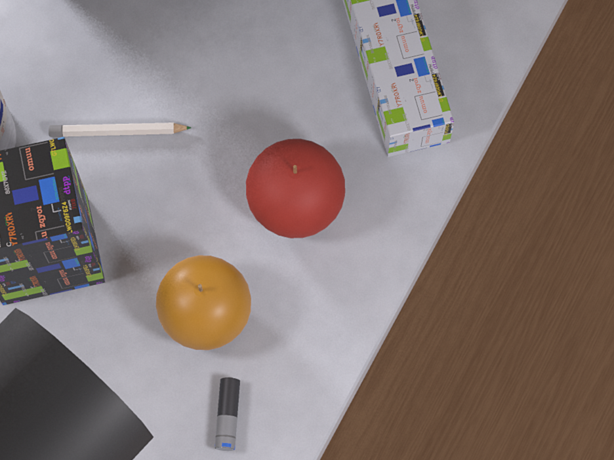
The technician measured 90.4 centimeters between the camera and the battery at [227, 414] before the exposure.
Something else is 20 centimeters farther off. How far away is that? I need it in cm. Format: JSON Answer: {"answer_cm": 110.4}
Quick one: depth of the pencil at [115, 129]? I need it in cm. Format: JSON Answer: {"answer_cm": 96.7}
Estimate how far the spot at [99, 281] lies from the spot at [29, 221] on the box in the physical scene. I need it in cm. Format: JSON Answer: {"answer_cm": 9.7}
